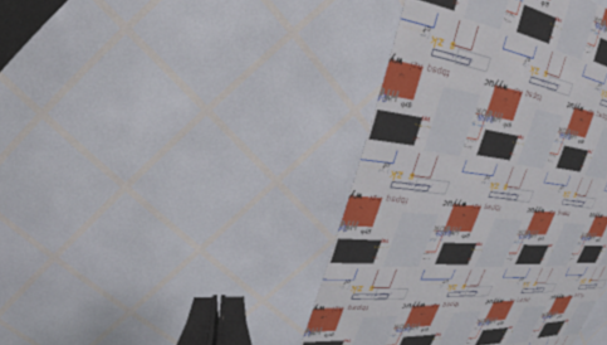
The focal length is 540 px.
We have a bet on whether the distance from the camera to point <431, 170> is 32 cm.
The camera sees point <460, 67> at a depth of 20.3 cm.
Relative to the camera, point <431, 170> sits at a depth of 21.9 cm.
